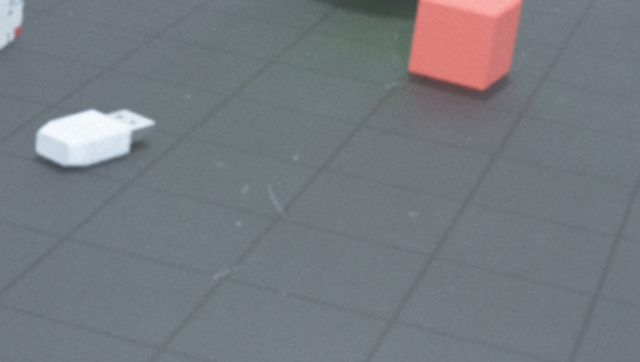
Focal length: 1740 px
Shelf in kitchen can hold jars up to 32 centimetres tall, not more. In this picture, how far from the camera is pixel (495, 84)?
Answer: 59 centimetres
